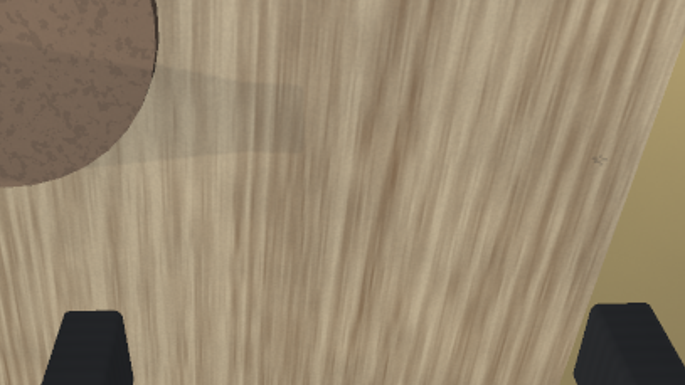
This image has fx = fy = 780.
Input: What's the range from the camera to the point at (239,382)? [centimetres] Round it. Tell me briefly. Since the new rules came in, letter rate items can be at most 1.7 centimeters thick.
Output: 23 centimeters, roughly.
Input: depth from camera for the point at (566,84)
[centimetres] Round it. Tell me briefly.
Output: Depth: 17 centimeters.
